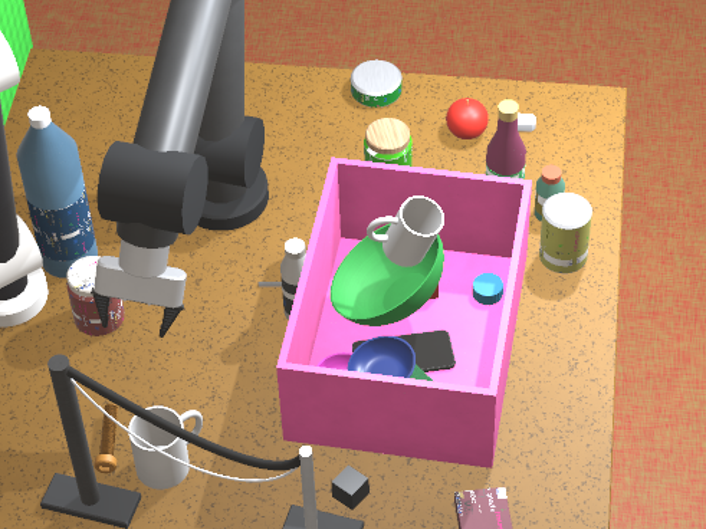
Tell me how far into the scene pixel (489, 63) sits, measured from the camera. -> 4.23 m
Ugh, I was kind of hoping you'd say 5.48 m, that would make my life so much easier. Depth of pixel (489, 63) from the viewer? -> 4.23 m
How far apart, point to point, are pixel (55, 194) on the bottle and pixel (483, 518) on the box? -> 0.78 m
